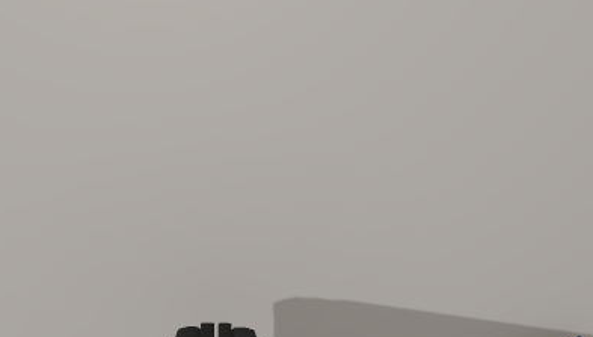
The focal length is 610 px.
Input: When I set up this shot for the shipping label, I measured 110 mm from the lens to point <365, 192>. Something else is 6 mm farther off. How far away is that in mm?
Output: 116
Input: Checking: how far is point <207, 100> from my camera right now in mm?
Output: 98
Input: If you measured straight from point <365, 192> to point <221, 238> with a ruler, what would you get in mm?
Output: 28
